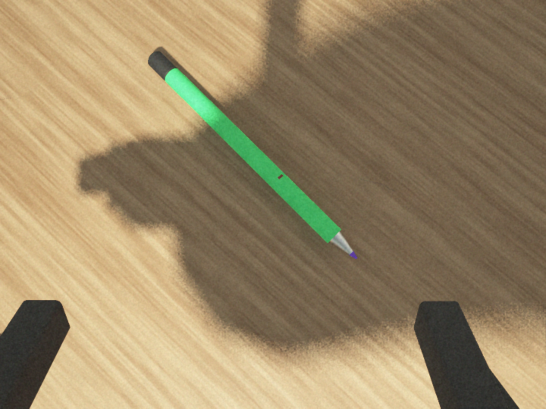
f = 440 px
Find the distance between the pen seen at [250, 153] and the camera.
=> 19.9 centimetres
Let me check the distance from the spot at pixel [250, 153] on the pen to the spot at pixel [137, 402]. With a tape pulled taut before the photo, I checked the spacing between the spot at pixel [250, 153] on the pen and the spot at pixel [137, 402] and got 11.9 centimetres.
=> 11.9 centimetres
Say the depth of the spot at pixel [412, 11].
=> 22 centimetres
